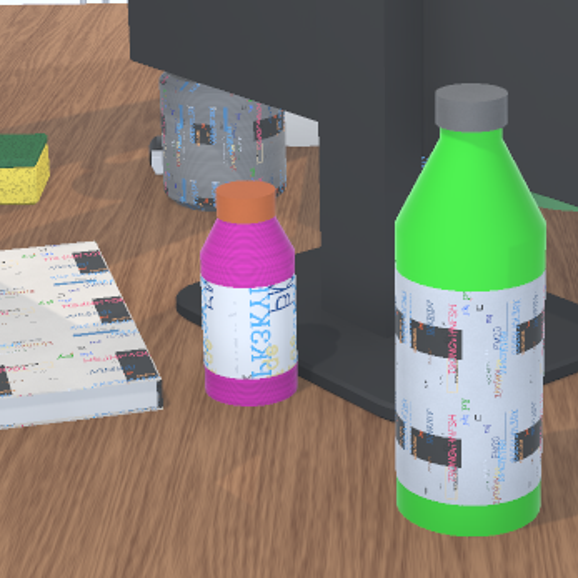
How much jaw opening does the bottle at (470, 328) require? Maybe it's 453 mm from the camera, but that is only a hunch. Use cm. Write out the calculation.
Distance from the camera ≈ 79.4 cm
Endpoints: (395, 309), (543, 309)
Span in the image = 543 - 395 = 148 px
Focal length ≈ 1860 px
Real span = distance from the camera * span in the image / focal length = 79.4 * 148 / 1860 = 6.3 cm
